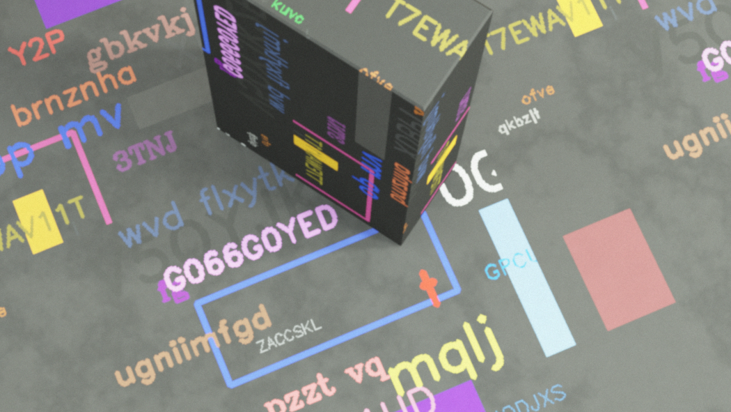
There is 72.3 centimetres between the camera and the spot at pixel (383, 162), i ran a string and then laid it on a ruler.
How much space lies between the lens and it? 72.3 centimetres
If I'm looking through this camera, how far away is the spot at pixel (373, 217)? 80.9 centimetres
